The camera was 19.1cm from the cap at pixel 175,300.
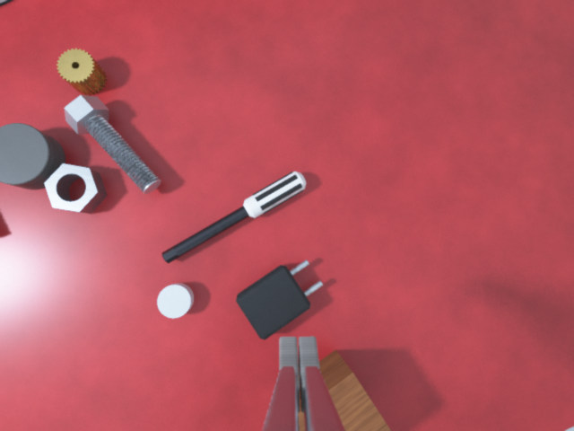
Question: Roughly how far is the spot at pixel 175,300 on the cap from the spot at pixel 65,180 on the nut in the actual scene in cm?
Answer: ~9.2cm

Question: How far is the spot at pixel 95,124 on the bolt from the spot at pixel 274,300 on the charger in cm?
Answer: ~14cm

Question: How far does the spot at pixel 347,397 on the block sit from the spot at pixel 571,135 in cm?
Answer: ~22.8cm

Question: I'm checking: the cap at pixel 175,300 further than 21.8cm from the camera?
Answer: no

